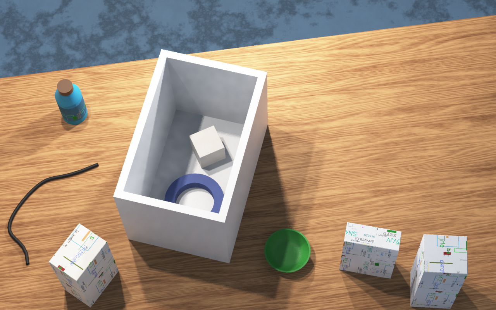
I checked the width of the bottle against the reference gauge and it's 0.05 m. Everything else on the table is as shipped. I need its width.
0.05 m
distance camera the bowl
2.1 m
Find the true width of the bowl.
0.08 m
